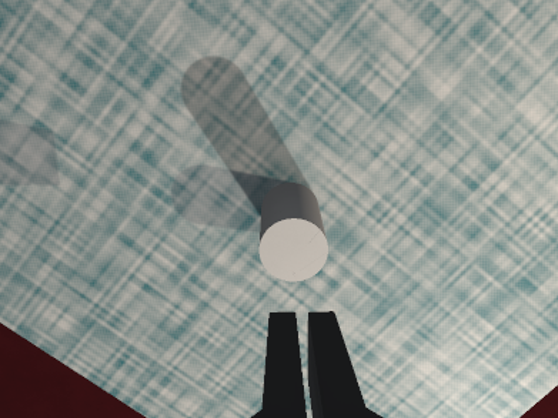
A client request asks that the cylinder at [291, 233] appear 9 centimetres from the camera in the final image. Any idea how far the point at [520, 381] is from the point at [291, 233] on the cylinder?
Estimated: 17.6 centimetres.
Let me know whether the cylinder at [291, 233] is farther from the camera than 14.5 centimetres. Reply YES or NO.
YES
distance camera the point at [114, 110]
I'd estimate 25.7 centimetres.
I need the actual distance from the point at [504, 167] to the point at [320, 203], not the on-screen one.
About 9.1 centimetres.
